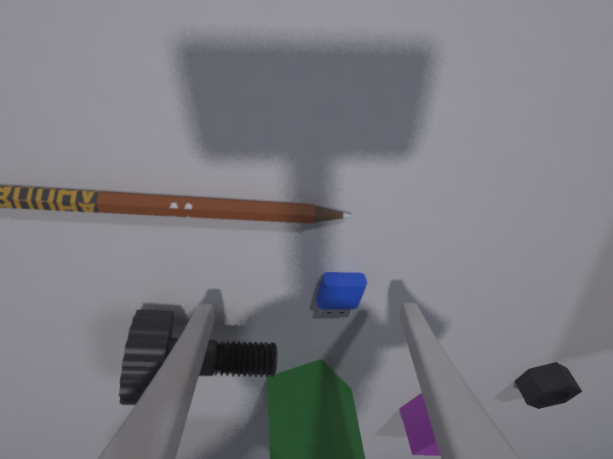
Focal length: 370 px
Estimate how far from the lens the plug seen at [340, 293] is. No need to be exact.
Approximately 16 cm.
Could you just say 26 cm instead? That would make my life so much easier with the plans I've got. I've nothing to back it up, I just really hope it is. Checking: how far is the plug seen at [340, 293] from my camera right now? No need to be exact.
Approximately 16 cm.
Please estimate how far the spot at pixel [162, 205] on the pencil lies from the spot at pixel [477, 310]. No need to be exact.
Approximately 17 cm.
